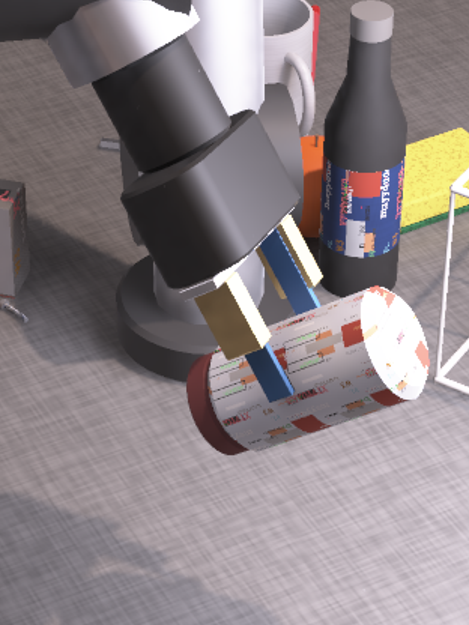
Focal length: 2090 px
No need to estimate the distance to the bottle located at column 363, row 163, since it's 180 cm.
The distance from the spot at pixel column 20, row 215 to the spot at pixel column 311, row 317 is 53.6 cm.
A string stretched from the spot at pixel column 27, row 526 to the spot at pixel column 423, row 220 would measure 53.7 cm.
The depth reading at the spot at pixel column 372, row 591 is 160.1 cm.
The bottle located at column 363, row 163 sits 180 cm from the camera.
